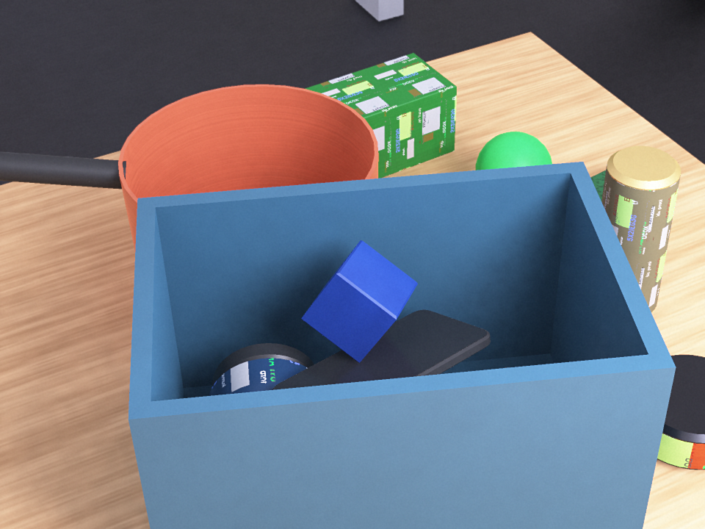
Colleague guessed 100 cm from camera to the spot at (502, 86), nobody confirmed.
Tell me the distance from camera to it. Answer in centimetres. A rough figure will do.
123 cm
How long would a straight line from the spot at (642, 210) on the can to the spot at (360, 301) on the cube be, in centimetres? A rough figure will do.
24 cm
